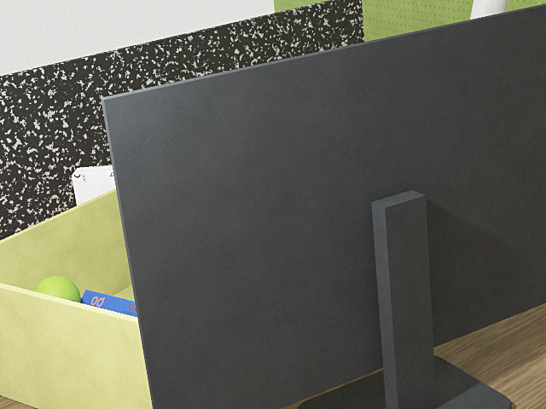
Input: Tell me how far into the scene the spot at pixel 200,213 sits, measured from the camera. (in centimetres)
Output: about 93.4 cm
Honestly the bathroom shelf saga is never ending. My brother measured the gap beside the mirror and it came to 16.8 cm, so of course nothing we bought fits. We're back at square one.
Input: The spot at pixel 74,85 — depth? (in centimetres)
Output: about 195.1 cm
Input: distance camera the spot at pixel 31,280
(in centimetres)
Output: about 140 cm
